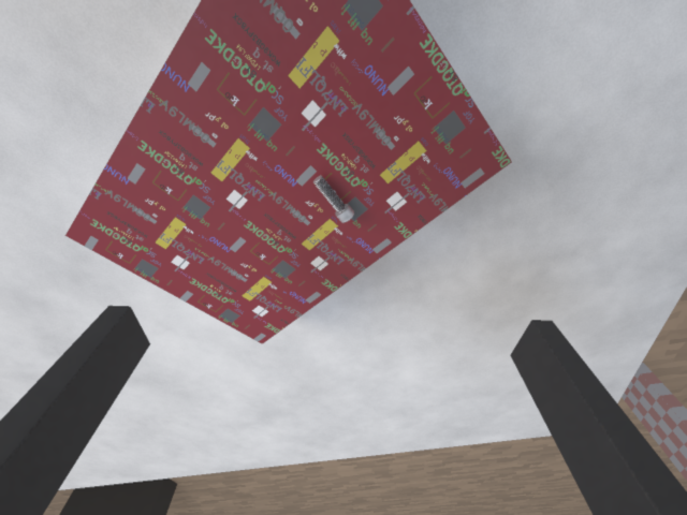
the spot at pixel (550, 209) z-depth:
180 millimetres
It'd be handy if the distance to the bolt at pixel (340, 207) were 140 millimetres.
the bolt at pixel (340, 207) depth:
136 millimetres
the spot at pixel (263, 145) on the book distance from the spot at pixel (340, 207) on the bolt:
41 millimetres
